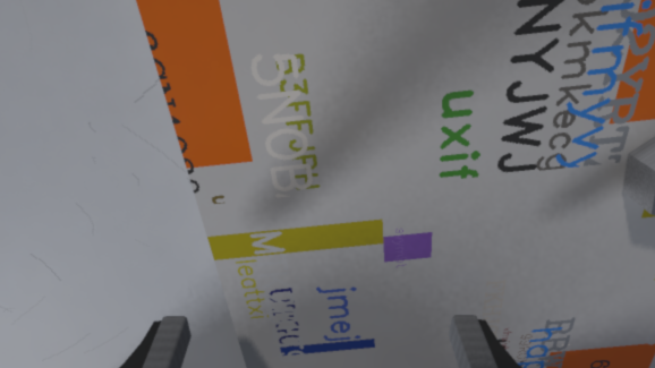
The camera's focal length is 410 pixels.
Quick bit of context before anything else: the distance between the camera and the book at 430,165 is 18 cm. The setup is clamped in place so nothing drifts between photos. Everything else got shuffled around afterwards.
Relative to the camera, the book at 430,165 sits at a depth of 18 cm.
